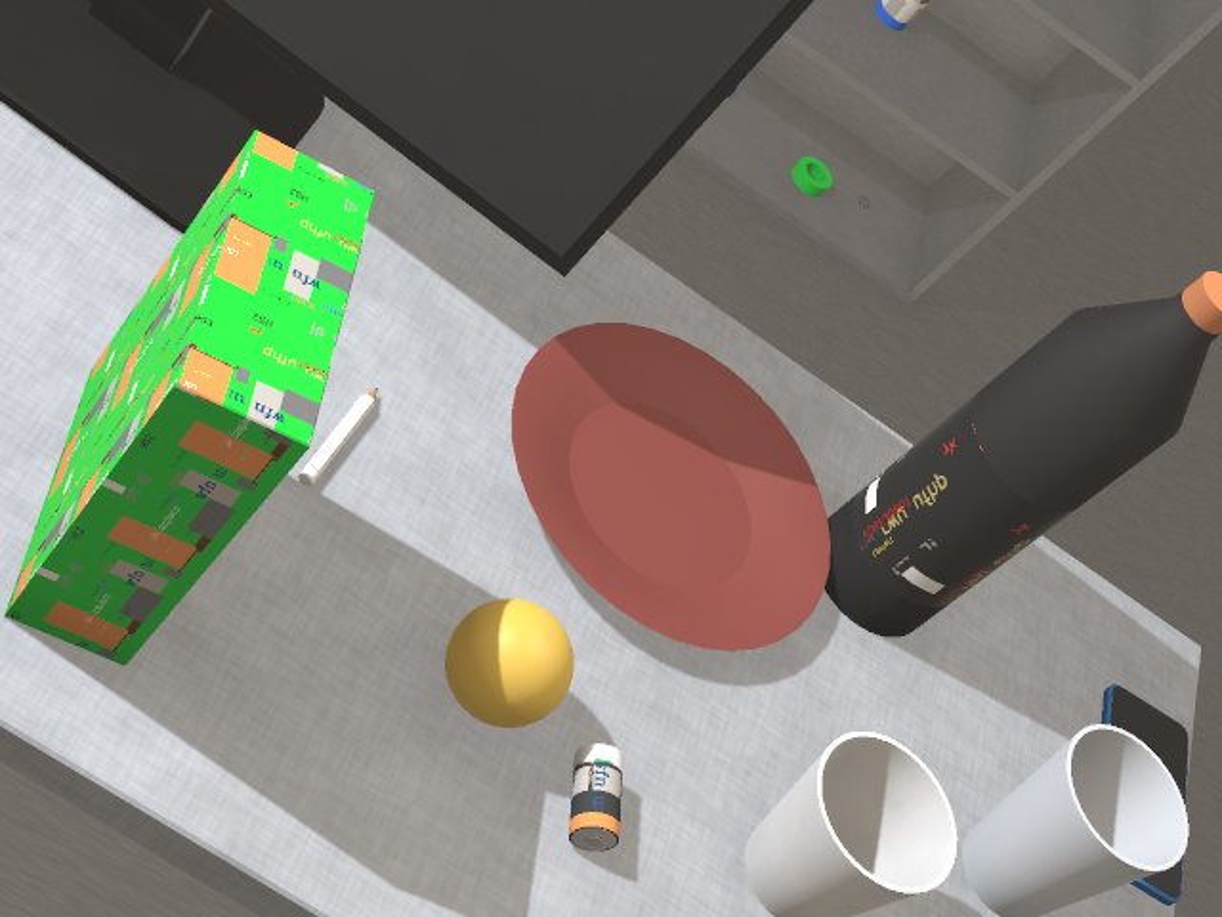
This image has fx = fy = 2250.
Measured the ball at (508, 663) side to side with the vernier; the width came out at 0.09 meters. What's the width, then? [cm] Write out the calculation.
Real size ≈ 9.0 cm (as stated)
So the width is 9.0 cm.
